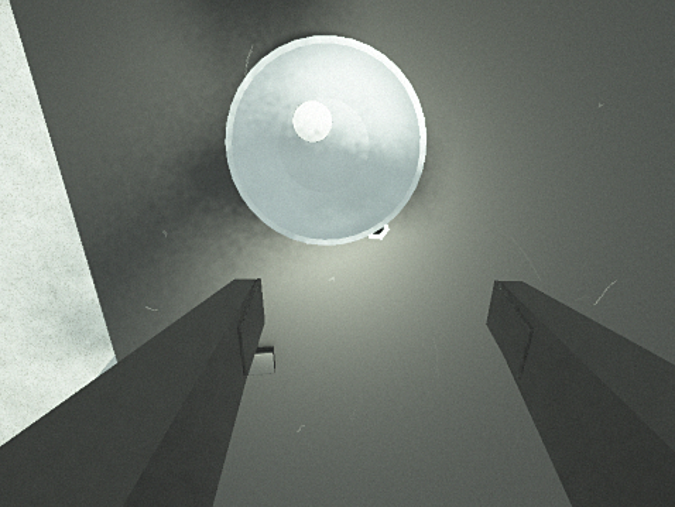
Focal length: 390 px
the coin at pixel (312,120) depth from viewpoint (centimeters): 22.1
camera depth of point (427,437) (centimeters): 29.8
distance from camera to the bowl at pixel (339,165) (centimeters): 23.2
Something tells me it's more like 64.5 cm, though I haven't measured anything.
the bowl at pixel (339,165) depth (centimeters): 23.2
